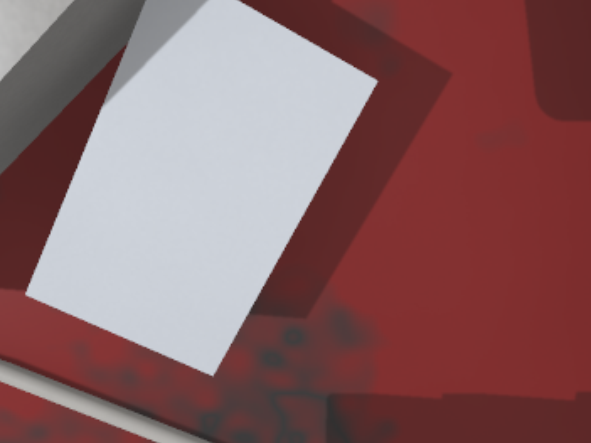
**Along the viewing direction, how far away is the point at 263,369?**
109 mm

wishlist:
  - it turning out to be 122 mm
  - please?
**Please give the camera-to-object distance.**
109 mm

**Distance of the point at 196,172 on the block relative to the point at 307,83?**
18 mm

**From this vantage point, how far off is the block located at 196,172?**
76 mm

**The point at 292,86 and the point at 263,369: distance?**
59 mm

